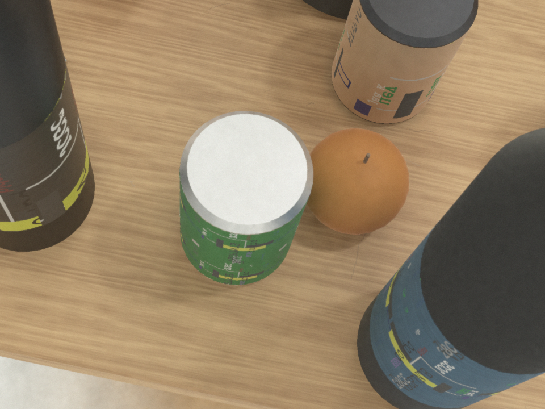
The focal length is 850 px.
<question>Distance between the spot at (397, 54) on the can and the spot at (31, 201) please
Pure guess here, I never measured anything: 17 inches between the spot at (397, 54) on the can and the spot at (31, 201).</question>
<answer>9.2 inches.</answer>
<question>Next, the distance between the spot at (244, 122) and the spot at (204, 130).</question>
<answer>0.9 inches.</answer>
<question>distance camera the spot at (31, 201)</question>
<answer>18.7 inches.</answer>
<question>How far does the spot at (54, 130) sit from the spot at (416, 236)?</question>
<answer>10.4 inches.</answer>
